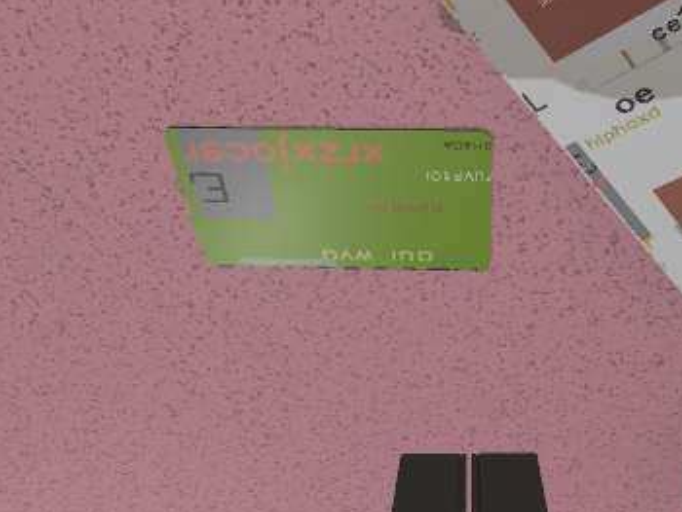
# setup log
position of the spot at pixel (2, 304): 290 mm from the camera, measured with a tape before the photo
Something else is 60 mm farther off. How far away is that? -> 350 mm
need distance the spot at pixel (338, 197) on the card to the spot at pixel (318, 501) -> 186 mm
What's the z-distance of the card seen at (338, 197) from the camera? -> 231 mm
